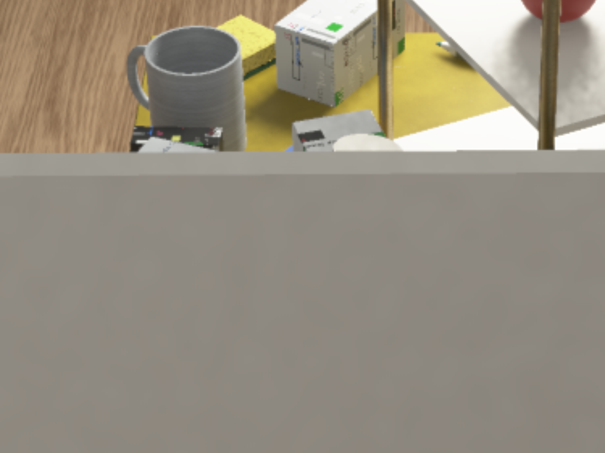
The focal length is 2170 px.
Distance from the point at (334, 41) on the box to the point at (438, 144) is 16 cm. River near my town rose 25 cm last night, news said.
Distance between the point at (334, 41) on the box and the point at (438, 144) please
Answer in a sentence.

A string stretched from the point at (334, 41) on the box to the point at (438, 144) would measure 16 cm.

